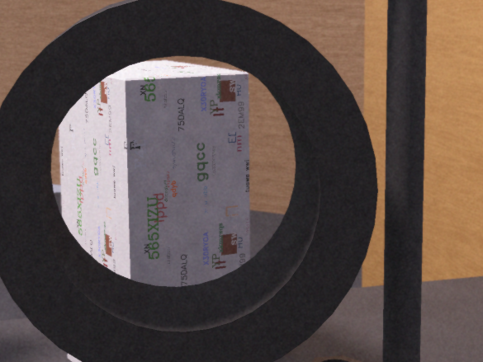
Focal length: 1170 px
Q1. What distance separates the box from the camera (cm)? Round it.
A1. 56 cm

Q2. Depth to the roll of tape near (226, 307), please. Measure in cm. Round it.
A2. 34 cm

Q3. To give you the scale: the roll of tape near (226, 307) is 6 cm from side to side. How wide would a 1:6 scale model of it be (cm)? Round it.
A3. 1 cm

